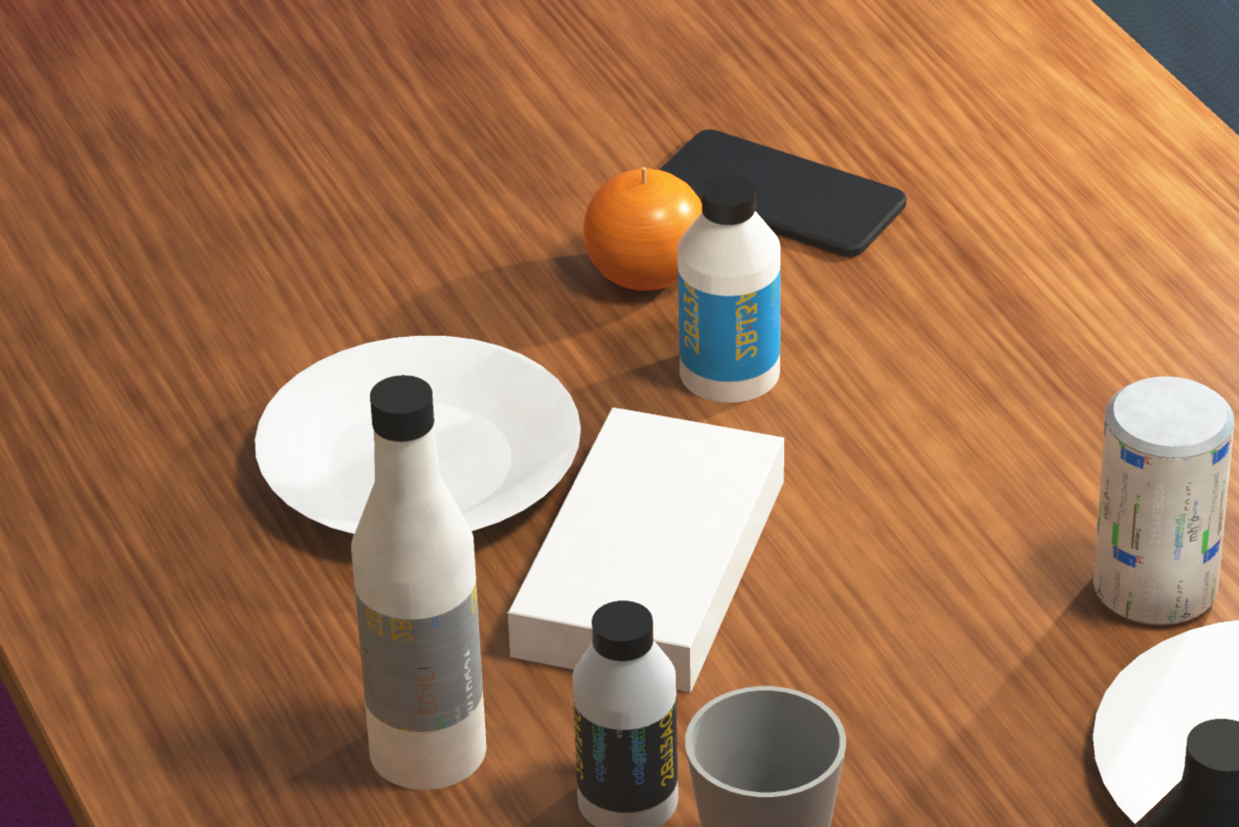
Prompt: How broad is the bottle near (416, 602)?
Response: 0.06m.

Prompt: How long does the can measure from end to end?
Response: 0.13m.

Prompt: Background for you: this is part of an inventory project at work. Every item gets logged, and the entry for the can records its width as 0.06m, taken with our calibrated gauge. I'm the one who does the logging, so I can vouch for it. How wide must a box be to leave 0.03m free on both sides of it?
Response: 0.12m.

